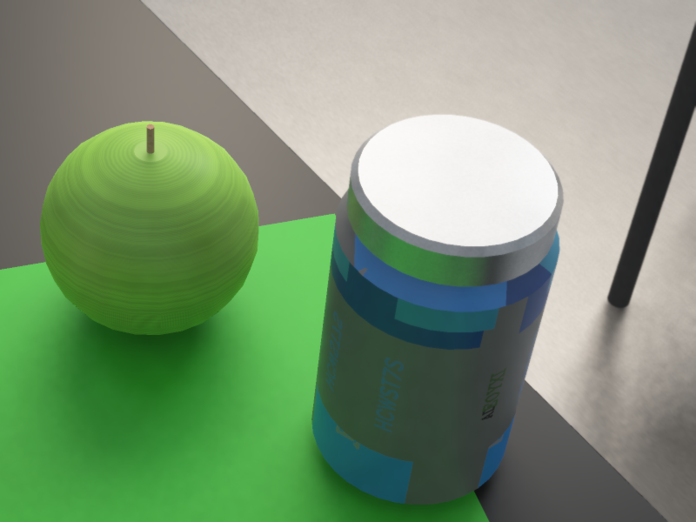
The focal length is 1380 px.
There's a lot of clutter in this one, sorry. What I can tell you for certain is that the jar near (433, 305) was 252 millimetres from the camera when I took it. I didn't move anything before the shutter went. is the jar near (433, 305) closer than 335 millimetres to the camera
yes
